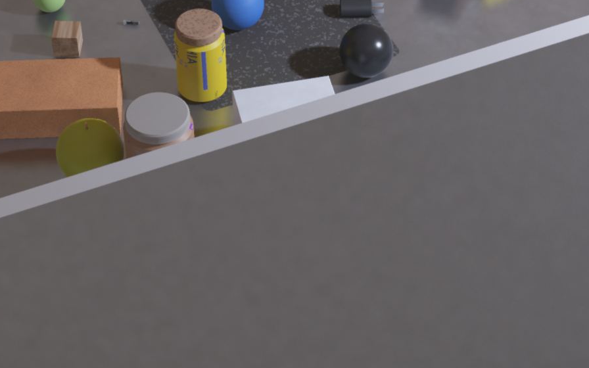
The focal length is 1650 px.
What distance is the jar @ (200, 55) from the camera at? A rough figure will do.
about 196 cm
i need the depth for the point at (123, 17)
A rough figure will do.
about 214 cm
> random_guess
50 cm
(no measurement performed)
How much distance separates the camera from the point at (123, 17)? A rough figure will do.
about 214 cm
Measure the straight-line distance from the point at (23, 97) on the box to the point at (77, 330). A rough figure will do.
about 62 cm
